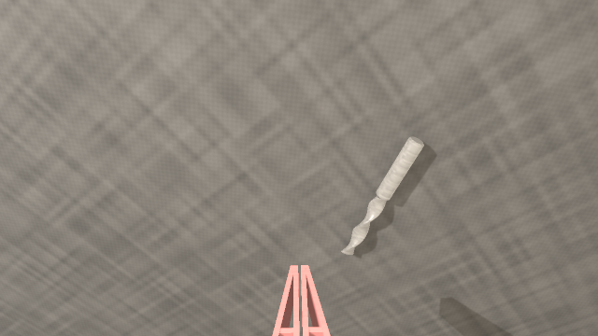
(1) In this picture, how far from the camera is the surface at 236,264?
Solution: approx. 8.1in
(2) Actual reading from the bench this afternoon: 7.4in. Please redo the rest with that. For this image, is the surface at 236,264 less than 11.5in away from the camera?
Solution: yes
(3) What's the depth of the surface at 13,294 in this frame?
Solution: approx. 8.3in
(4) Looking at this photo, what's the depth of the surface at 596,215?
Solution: approx. 6.3in
